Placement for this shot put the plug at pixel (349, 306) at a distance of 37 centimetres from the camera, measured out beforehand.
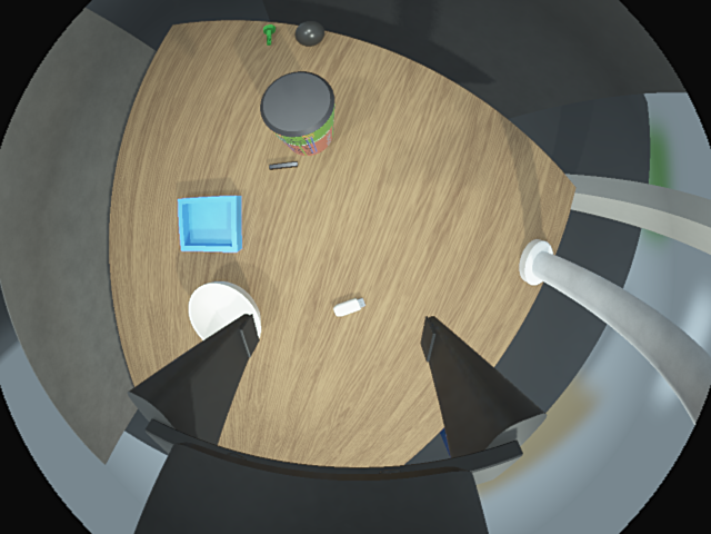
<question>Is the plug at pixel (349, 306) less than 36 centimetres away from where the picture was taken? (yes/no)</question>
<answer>No.</answer>
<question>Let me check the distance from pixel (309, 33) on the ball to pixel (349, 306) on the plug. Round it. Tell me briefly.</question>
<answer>Straight line: 42 centimetres.</answer>
